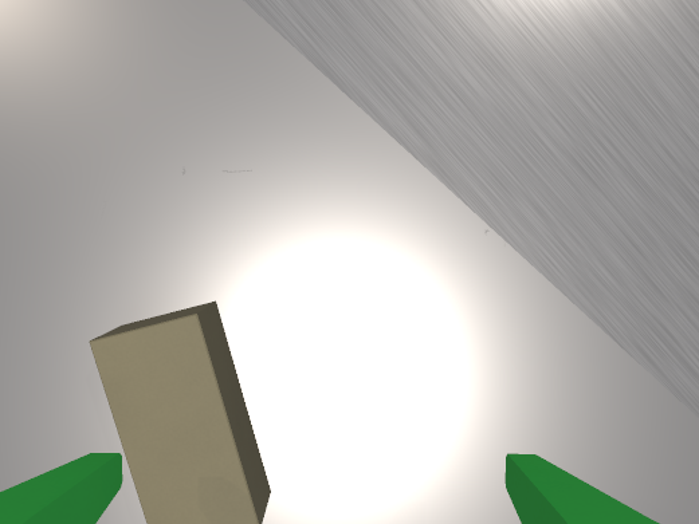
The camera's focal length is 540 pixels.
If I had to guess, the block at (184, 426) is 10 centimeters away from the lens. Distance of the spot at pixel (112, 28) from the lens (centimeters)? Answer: About 16.5 centimeters from the camera.
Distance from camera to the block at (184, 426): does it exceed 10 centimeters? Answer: yes
